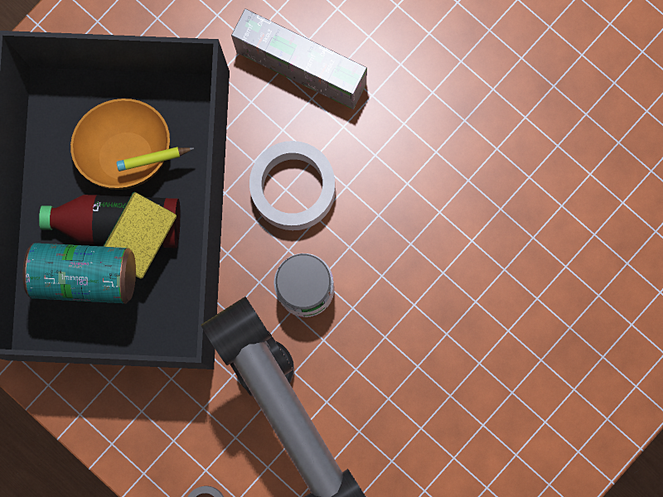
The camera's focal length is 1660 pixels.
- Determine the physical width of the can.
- About 0.06 m
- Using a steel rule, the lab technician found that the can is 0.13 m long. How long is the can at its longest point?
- 0.13 m
